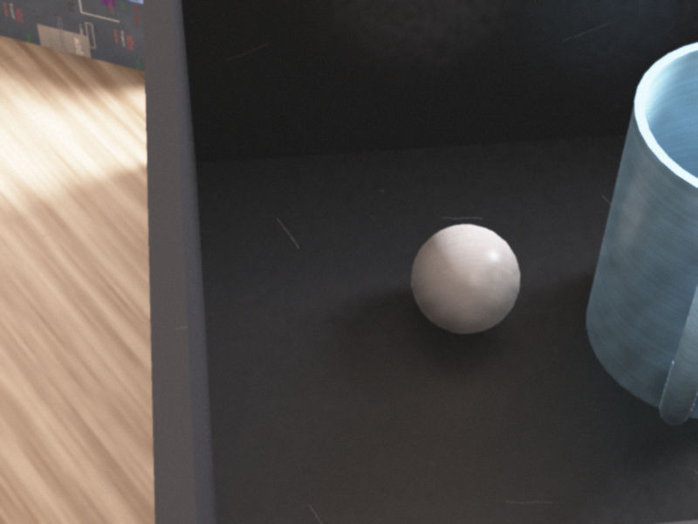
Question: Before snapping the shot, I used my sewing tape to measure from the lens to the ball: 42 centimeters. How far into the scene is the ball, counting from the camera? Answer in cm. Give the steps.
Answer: Distance from the camera = 42.0 cm (your figure)
No estimate is needed, so the answer is 42.0 cm.
